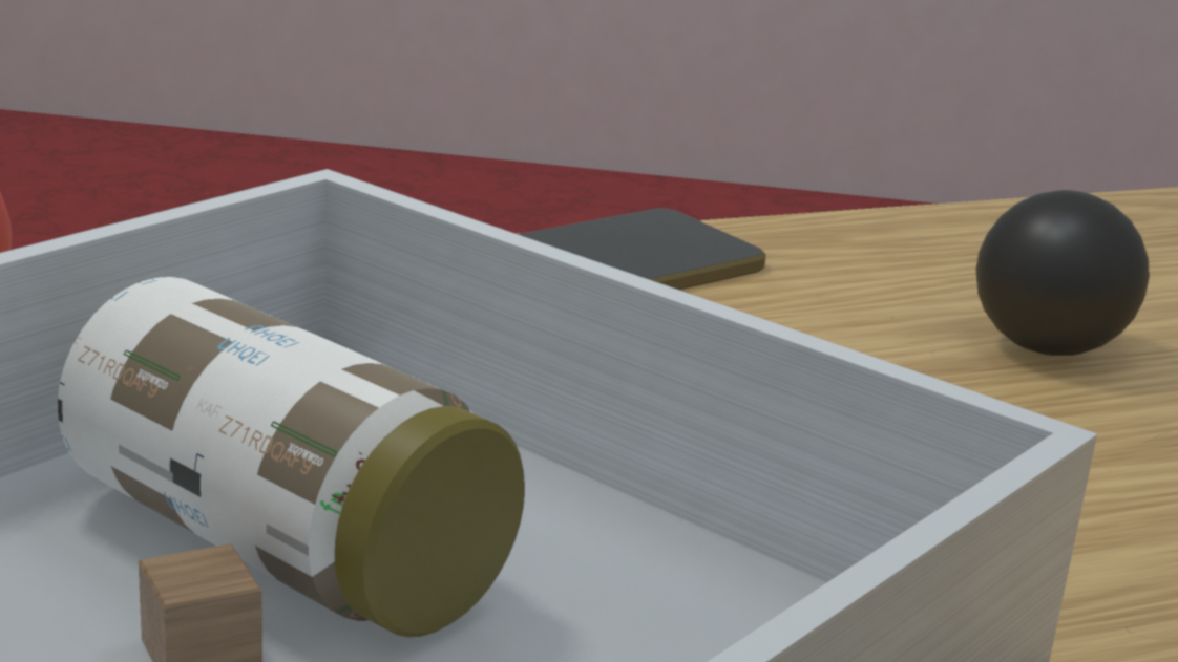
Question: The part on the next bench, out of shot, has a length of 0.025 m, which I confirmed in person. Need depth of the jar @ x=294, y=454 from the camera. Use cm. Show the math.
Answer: Real size ≈ 6.6 cm
Endpoints: (243, 560), (336, 344)
Apparent size = sqrt((336 - 243)^2 + (560 - 344)^2) = 235 px
Focal length ≈ 1730 px
Distance from the camera = focal length * real size / apparent size = 1730 * 6.6 / 235 = 48.6 cm
